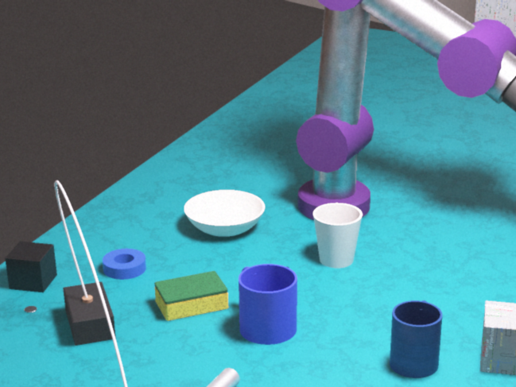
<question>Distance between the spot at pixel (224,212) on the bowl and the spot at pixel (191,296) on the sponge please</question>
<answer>0.33 metres</answer>
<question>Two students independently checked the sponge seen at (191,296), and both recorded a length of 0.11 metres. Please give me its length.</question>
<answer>0.11 metres</answer>
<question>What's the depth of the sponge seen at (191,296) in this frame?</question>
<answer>1.67 metres</answer>
